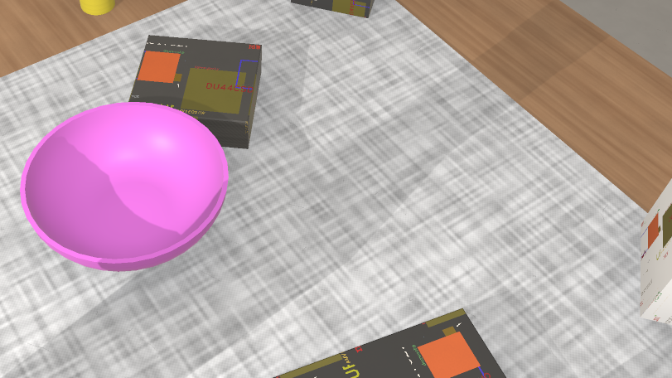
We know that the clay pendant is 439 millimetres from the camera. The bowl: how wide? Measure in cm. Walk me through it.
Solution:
Distance from the camera: about 48.4 cm
Edges: (20, 186), (226, 186)
Size in pixels = 226 - 20 = 206 px
Focal length: about 790 px
Actual size = distance from the camera * size in pixels / focal length = 48.4 * 206 / 790 = 12.6 cm
